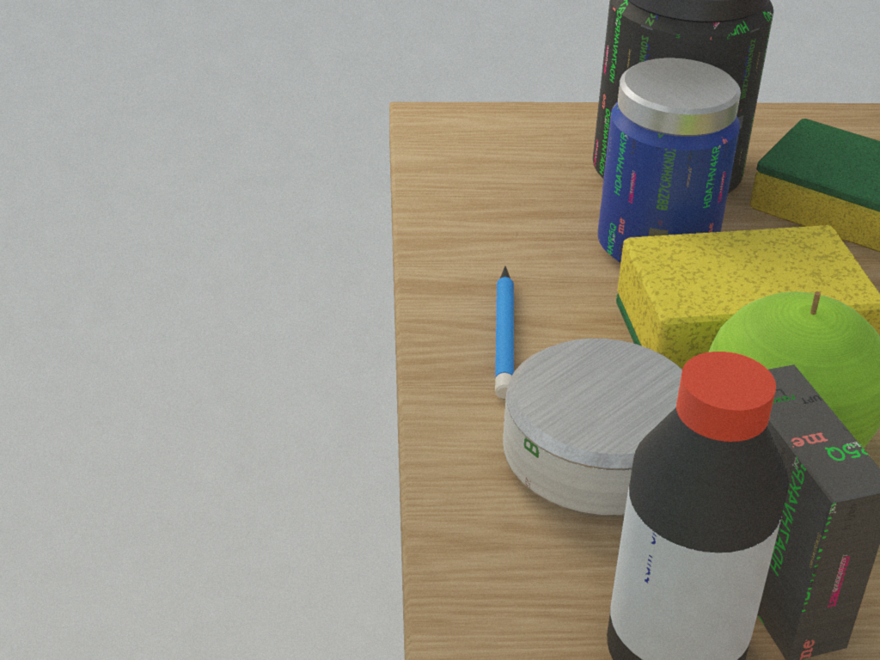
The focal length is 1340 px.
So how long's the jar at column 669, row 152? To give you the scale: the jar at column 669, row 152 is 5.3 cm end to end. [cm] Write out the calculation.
True size = 5.3 cm (from the question)
Answer: 5.3 cm
